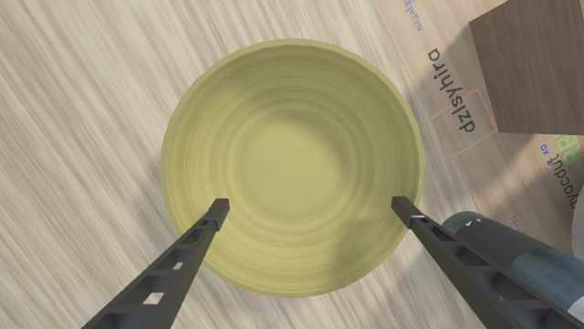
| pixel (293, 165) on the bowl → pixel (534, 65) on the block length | 14.9 centimetres. |
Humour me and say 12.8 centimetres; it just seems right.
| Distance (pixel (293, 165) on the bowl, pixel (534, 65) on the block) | 14.9 centimetres. |
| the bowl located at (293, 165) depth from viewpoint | 16.5 centimetres. |
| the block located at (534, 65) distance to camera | 13 centimetres. |
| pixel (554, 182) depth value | 17.8 centimetres. |
